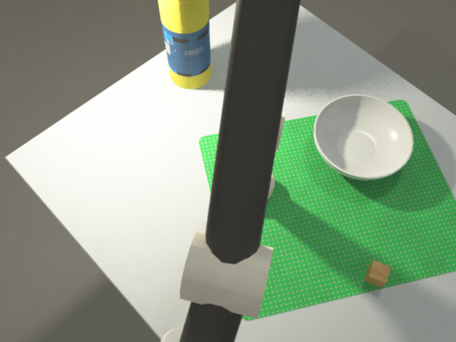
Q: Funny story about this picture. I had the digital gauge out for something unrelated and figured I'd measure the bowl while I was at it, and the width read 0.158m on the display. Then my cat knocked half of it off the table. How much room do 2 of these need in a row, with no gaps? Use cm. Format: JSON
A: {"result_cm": 31.6}
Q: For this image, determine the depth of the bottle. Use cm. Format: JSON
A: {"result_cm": 65.8}
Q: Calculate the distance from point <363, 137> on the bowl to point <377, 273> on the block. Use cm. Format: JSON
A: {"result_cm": 24.7}
